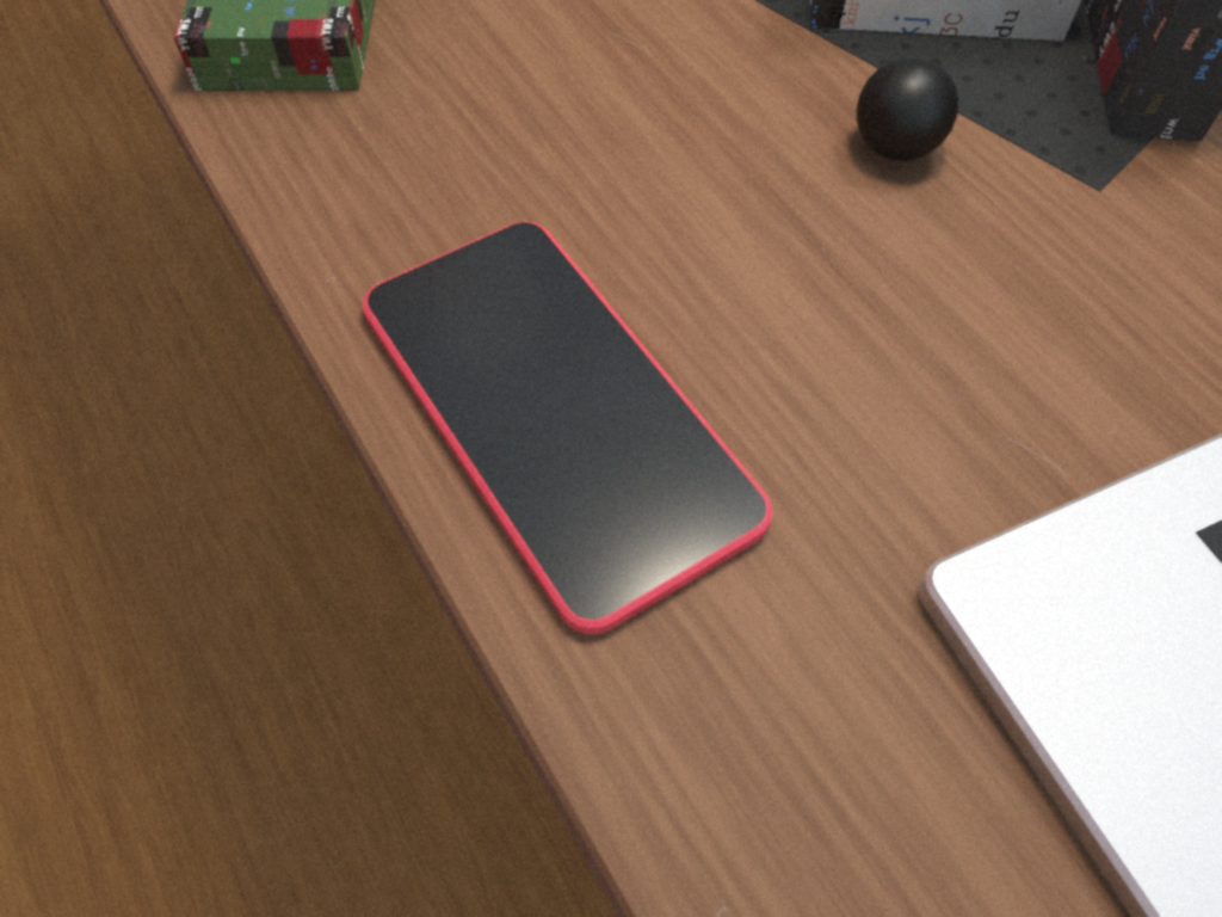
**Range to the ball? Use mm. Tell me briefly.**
Looks like 388 millimetres.

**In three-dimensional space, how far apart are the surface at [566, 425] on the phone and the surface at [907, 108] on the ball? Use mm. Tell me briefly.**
187 millimetres or so.

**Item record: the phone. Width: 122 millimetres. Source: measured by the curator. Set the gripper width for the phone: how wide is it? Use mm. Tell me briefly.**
122 millimetres wide.

